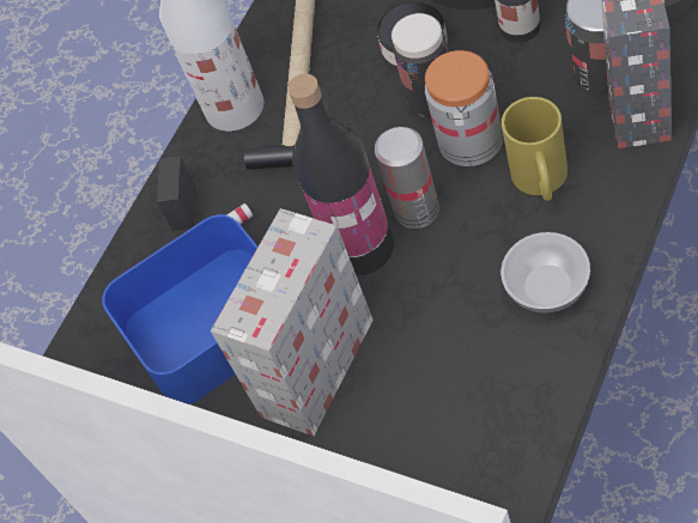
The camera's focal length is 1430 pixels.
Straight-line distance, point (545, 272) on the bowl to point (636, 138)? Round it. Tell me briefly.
Estimated: 0.2 m.
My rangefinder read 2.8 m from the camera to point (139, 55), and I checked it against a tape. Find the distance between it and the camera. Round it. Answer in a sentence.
It's 2.8 m.
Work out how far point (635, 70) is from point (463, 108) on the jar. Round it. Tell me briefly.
Straight line: 0.2 m.
